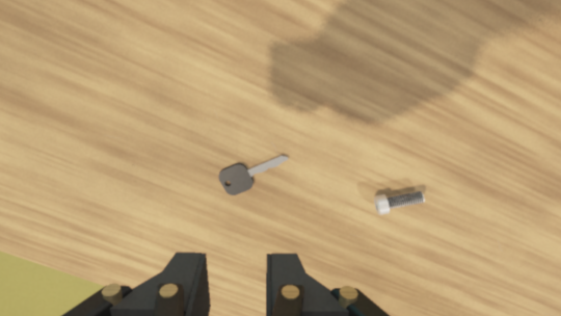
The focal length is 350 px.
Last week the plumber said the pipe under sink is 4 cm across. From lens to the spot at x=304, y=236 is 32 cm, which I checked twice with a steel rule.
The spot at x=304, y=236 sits 32 cm from the camera.
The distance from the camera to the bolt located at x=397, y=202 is 29 cm.
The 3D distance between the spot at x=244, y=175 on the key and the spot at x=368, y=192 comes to 11 cm.
